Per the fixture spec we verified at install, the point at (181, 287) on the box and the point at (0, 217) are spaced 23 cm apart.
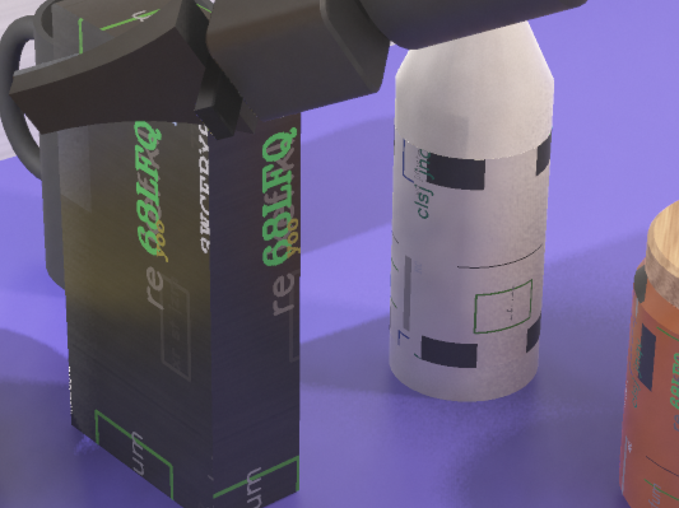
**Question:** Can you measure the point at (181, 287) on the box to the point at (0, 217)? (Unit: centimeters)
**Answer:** 23 centimetres.

